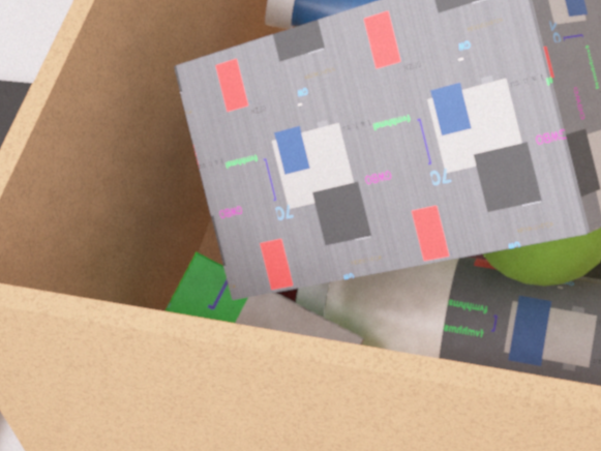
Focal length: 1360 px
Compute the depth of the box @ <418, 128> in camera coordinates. 485 mm
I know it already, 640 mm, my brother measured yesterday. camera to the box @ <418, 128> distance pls 640 mm
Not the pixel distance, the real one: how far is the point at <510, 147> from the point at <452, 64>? 47 mm
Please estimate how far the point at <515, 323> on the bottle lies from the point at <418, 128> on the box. 167 mm
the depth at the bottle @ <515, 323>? 757 mm
